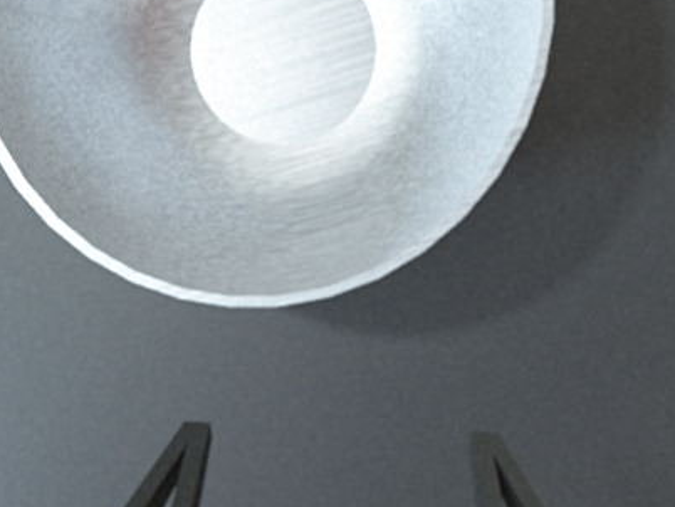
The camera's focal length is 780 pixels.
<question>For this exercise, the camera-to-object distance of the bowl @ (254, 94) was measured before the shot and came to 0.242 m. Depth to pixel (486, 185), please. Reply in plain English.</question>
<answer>Pixel (486, 185) is at a depth of 0.183 m.</answer>
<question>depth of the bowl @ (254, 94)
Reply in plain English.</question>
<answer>The bowl @ (254, 94) has a depth from the camera of 0.242 m.</answer>
